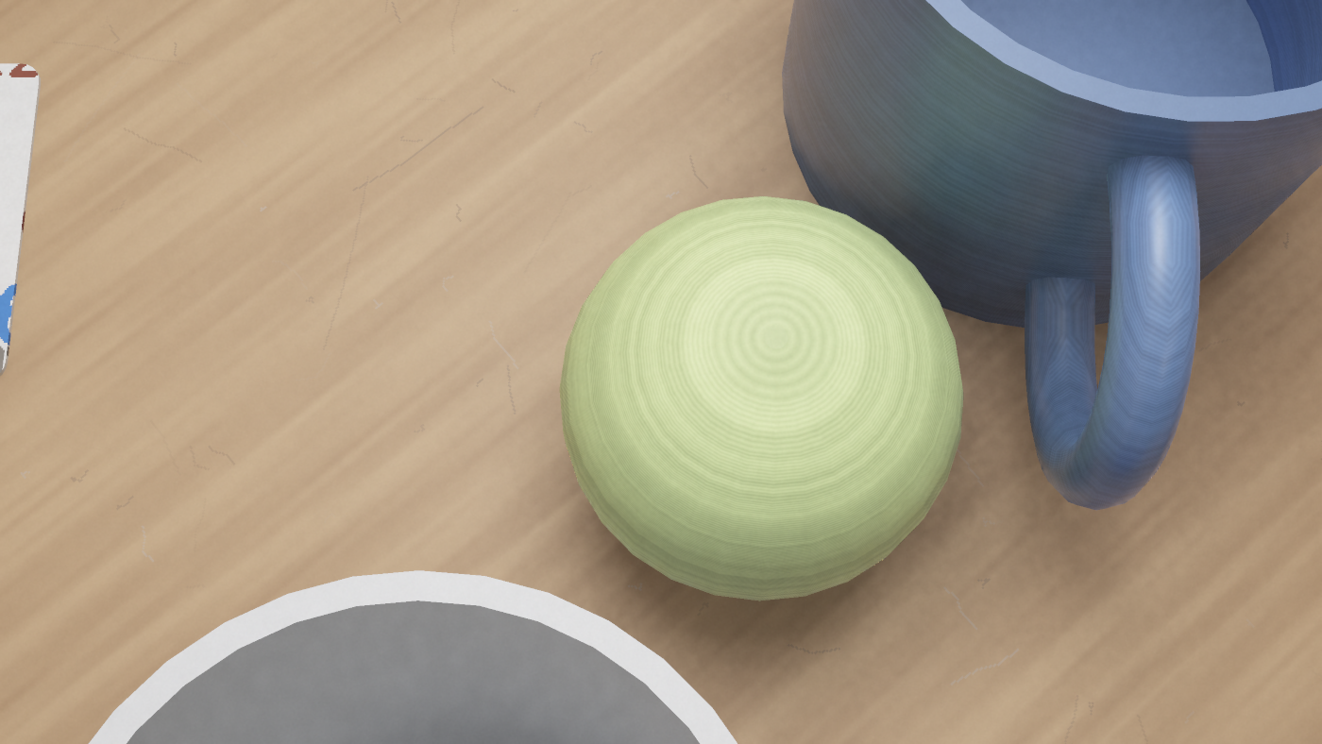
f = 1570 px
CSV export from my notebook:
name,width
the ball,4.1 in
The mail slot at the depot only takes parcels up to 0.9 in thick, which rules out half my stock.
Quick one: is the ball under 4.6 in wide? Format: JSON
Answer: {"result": true}
